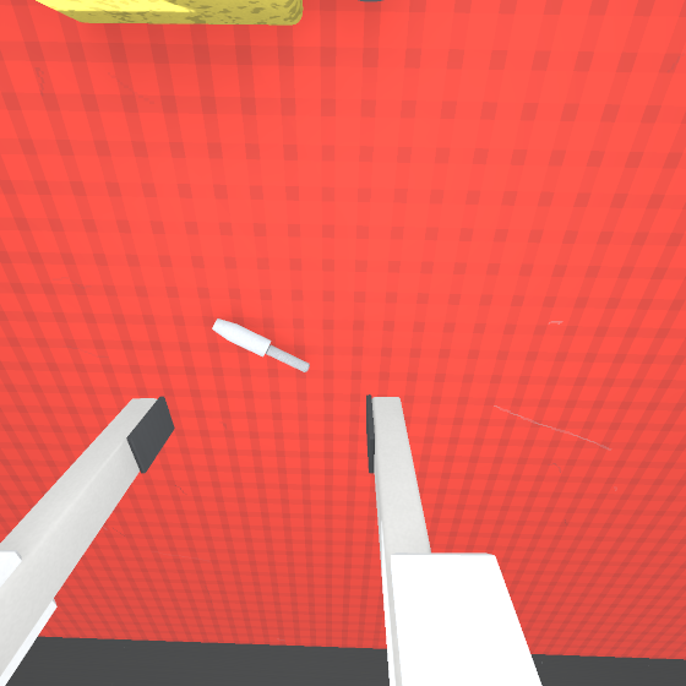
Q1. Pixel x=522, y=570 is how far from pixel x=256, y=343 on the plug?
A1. roughly 211 mm

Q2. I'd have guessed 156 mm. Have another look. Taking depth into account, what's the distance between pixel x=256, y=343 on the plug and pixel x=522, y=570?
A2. roughly 211 mm

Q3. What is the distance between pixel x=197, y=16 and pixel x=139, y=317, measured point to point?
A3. roughly 96 mm

